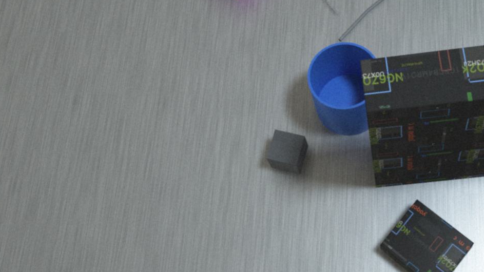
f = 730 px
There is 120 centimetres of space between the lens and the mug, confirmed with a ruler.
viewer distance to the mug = 120 centimetres
